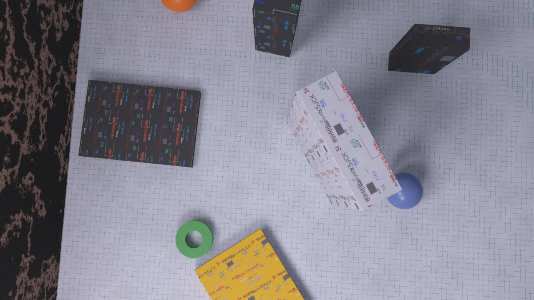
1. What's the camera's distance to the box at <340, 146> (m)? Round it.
About 0.62 m.
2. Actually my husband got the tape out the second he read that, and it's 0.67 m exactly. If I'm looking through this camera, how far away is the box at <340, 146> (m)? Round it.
0.67 m.
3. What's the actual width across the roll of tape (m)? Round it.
About 0.07 m.
